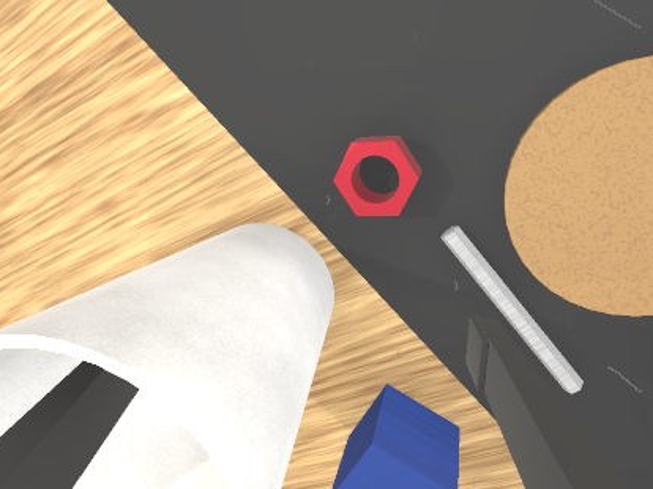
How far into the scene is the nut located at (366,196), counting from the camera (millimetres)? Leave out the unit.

174

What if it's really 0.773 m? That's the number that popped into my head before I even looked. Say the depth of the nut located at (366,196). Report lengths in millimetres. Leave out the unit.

174

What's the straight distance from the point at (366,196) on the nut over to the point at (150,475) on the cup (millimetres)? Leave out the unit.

115

